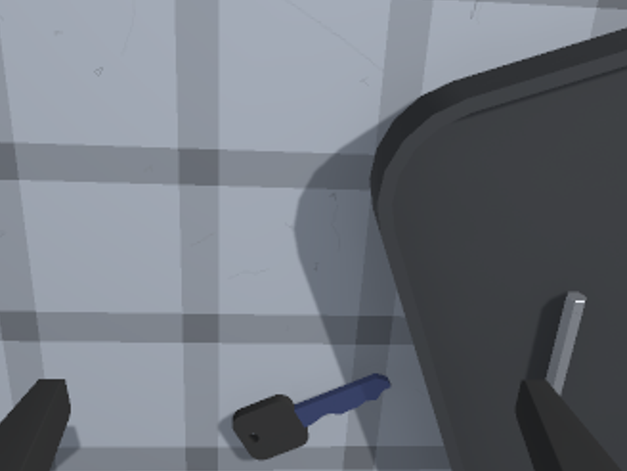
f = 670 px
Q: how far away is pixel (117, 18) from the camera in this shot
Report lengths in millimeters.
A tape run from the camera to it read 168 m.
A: About 168 mm, going by the photo. Is 168 m a typo?
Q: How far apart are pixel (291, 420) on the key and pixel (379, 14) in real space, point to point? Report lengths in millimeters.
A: Approx. 136 mm
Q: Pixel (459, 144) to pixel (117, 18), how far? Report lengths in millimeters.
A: Approx. 98 mm
